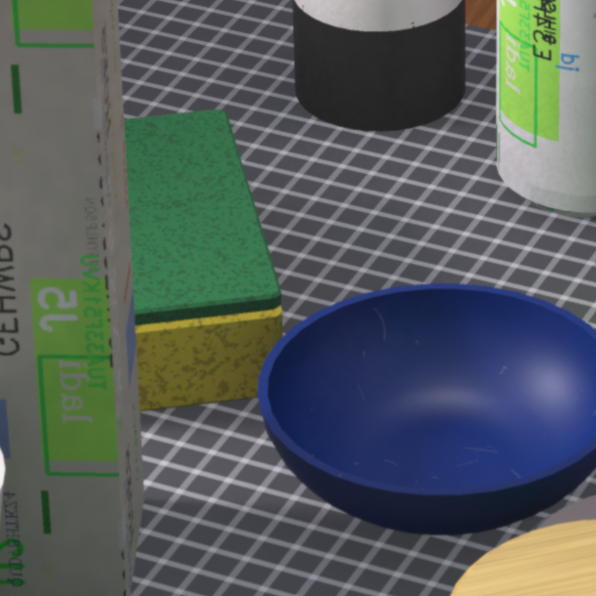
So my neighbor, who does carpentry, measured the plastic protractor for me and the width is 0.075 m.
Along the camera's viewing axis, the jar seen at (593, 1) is 1.37 m out.
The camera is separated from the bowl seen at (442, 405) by 1.33 m.
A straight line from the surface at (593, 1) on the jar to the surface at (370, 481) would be 0.21 m long.
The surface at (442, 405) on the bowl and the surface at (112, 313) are 0.16 m apart.
